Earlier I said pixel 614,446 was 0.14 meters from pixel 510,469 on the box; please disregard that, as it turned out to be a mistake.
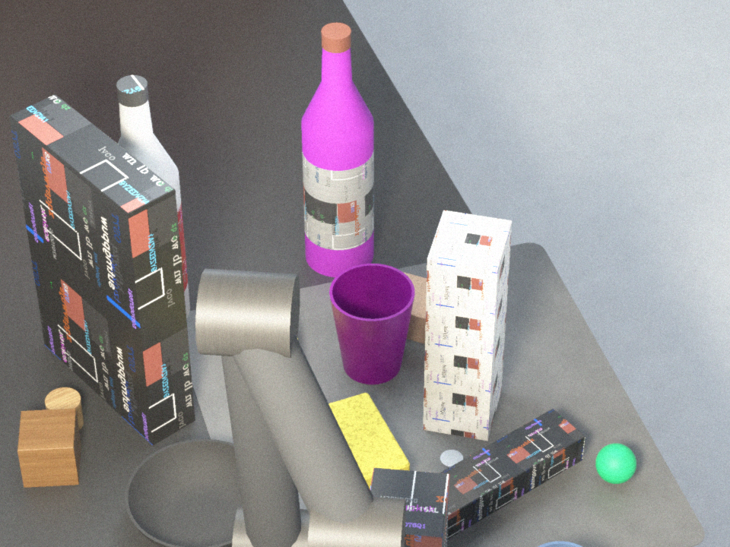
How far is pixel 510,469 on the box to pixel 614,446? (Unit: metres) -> 0.11 meters.
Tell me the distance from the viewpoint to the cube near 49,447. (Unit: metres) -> 1.88 meters.
